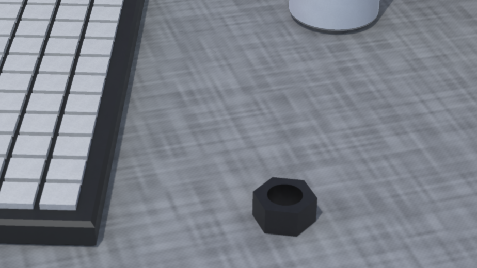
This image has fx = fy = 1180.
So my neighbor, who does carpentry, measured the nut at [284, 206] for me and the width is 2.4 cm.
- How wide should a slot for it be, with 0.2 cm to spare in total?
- It works out to 2.6 cm.
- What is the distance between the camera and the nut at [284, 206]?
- Depth: 44.1 cm.
